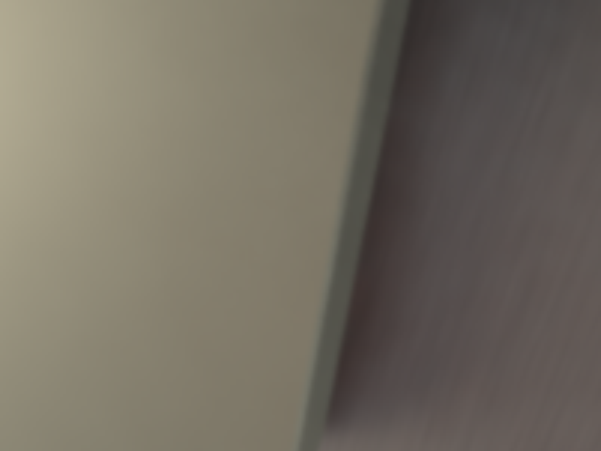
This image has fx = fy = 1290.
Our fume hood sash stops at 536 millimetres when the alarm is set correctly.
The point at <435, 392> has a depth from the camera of 229 millimetres.
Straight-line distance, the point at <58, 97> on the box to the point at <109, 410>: 53 millimetres.
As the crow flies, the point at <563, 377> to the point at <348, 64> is 77 millimetres.
